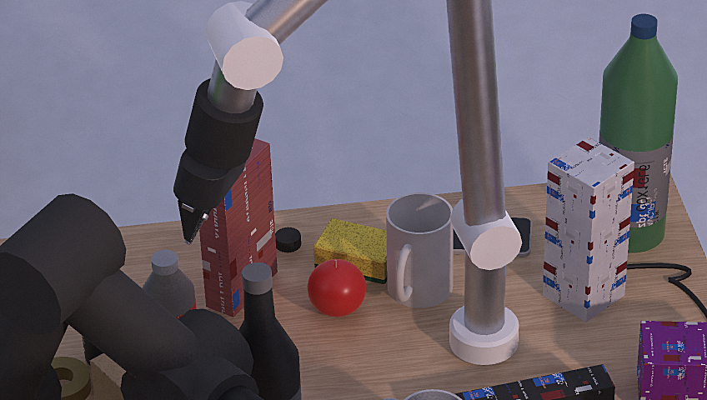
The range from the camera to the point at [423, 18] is 13.6 ft.
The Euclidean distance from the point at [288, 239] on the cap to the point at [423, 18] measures 5.2 ft.
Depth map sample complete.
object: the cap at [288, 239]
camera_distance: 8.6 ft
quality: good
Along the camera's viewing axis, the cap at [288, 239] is 8.6 ft out.
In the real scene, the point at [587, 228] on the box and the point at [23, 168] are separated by 5.3 ft, point to point.
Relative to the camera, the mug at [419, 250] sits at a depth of 8.1 ft.
